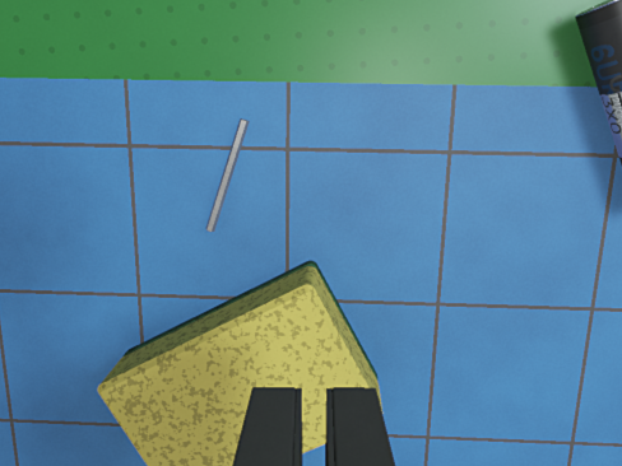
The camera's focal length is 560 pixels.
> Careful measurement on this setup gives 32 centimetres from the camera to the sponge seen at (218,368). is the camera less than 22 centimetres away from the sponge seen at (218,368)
no
